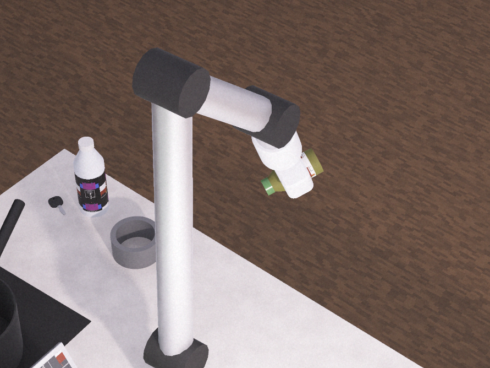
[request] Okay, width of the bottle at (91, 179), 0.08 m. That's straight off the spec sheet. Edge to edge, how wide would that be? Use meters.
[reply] 0.08 m
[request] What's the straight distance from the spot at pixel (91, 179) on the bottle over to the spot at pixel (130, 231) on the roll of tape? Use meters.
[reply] 0.18 m
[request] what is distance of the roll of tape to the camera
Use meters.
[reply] 3.72 m
